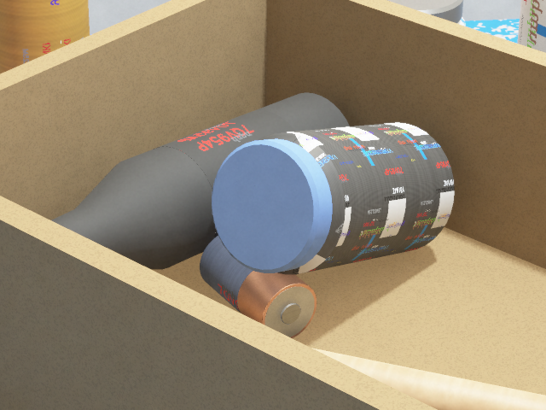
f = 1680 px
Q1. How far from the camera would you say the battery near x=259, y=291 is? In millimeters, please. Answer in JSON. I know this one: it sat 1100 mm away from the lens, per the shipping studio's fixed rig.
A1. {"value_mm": 1100}

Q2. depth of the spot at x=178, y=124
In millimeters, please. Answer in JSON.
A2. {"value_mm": 1244}

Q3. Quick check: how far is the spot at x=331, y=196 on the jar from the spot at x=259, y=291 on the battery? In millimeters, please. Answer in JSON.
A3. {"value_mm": 86}

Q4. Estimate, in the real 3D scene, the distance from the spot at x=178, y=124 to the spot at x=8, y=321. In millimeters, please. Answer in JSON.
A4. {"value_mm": 304}

